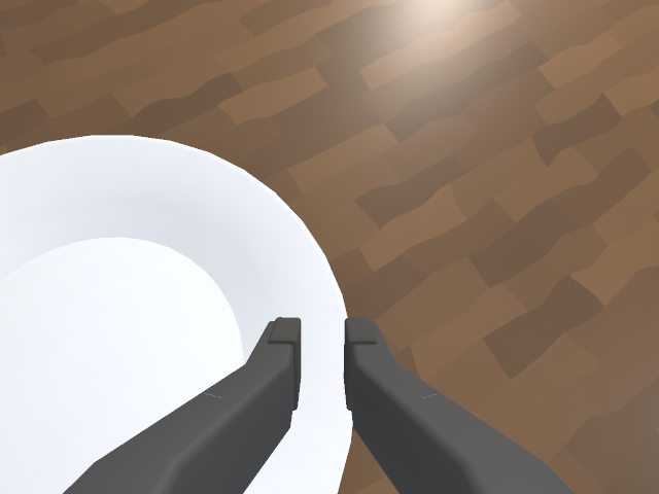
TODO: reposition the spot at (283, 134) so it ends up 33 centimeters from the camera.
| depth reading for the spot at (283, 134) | 24.9 centimeters |
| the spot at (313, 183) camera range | 23.9 centimeters |
